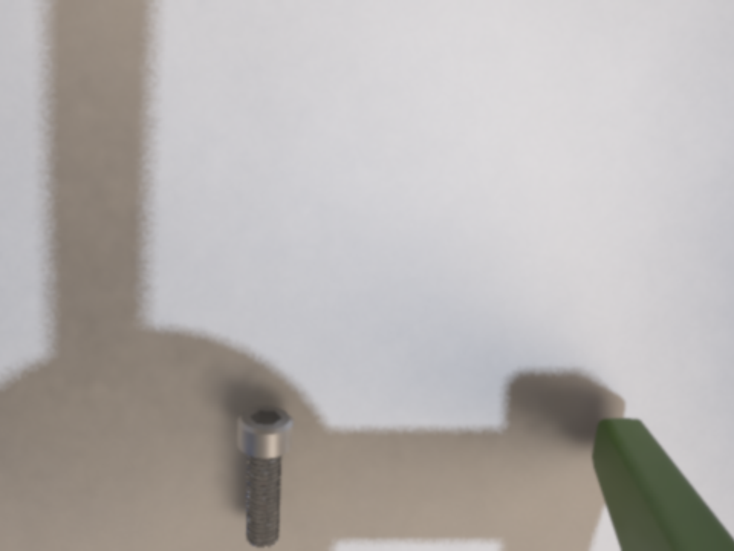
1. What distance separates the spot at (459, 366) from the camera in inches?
5.5
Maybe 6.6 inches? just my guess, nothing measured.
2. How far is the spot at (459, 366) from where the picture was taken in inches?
5.5
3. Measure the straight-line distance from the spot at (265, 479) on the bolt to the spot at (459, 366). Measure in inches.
1.5
